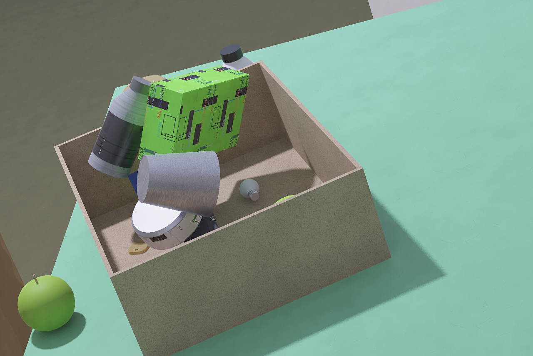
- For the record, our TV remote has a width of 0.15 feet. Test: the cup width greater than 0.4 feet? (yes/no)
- No
